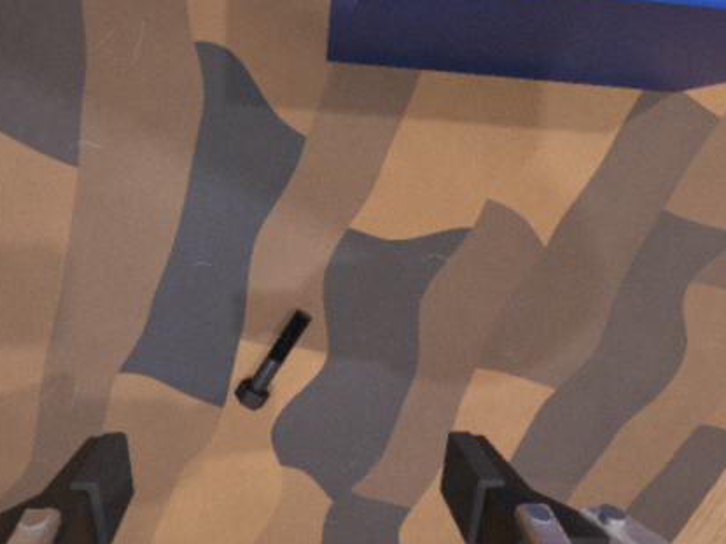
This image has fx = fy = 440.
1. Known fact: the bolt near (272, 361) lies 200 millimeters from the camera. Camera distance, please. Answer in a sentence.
That's given as 200 millimeters.
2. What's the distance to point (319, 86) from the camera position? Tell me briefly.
Depth: 191 millimeters.
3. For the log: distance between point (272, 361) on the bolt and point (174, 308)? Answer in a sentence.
I get 52 millimeters.
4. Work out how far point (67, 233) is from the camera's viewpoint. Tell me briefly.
179 millimeters.
